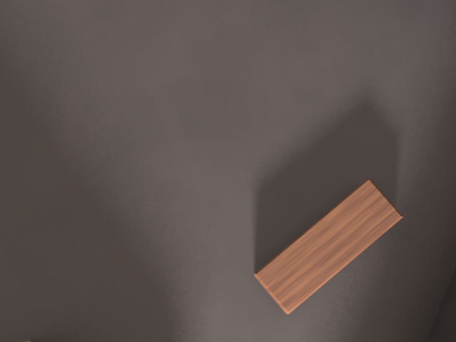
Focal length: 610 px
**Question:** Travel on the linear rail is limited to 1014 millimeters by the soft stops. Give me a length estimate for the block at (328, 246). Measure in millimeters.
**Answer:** It measures roughly 85 millimeters.

